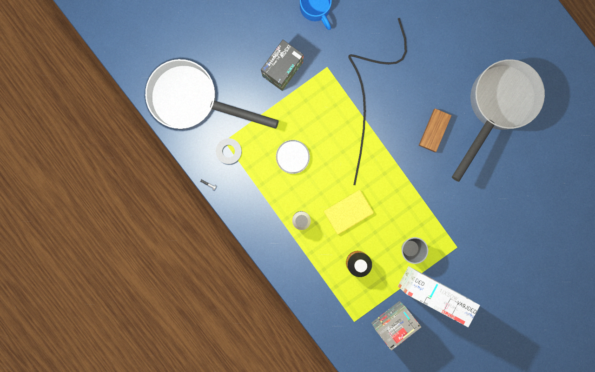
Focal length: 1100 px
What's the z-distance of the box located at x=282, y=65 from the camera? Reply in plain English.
Depth: 2.64 m.

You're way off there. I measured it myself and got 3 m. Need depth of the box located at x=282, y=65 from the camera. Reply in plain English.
3 m, going by the figure you gave.

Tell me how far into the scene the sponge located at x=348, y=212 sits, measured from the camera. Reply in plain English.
3.15 m.

